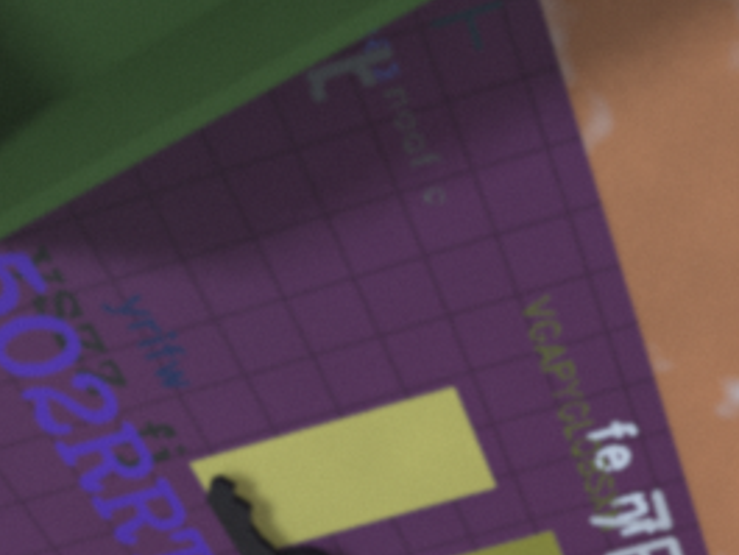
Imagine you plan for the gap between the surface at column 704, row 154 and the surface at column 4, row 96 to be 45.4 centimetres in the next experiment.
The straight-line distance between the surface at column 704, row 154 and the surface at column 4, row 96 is 10.5 centimetres.
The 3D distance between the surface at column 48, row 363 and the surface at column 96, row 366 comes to 0.8 centimetres.
